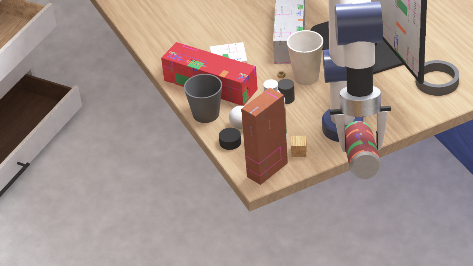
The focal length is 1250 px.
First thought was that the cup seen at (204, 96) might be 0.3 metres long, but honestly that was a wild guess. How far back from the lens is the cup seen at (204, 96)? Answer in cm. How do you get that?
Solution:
Physical size ≈ 10.7 cm
Endpoints: (202, 74), (202, 122)
Size in pixels = 122 - 74 = 48 px
Depth = focal length · physical size / size in pixels = 1250 · 10.7 / 48 = 278.6 cm
